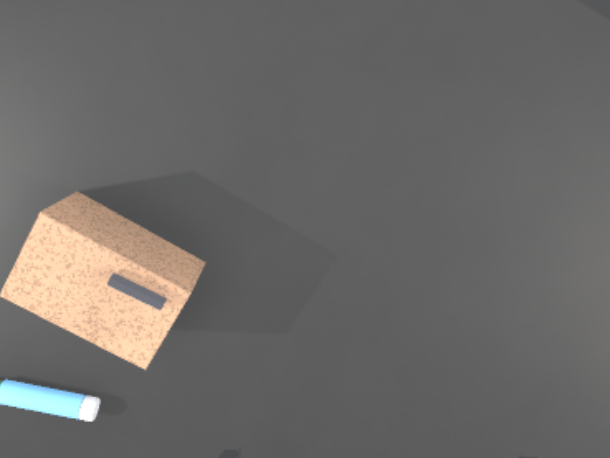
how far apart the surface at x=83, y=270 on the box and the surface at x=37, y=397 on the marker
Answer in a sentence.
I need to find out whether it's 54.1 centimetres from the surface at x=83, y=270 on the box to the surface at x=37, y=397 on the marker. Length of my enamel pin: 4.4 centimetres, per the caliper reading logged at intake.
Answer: From the surface at x=83, y=270 on the box to the surface at x=37, y=397 on the marker it is 14.4 centimetres.
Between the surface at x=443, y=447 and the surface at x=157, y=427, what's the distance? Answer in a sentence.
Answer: The distance from the surface at x=443, y=447 to the surface at x=157, y=427 is 23.8 centimetres.
